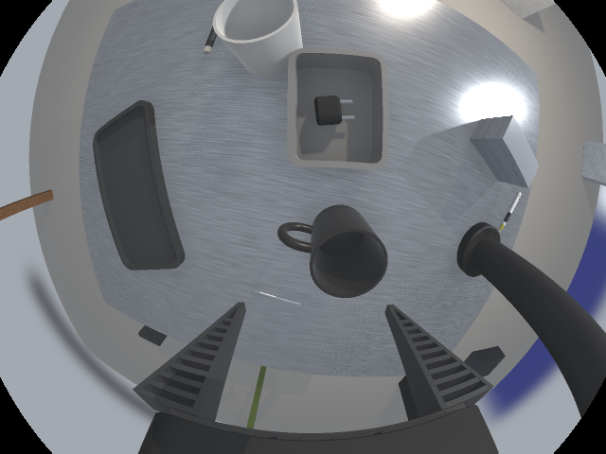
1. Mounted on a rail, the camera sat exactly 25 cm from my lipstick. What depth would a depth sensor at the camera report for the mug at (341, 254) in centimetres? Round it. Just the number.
27
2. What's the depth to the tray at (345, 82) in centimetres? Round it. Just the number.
20
